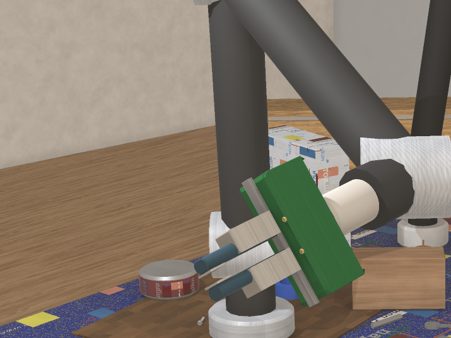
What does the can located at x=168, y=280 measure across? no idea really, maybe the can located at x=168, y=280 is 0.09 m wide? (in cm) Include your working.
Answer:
Depth ~ 188.3 cm
Edge pixels: (139, 279), (199, 279)
Span in the image = 199 - 139 = 60 px
Focal length ~ 1330 px
Real span = depth * span in the image / focal length = 188.3 * 60 / 1330 = 8.5 cm
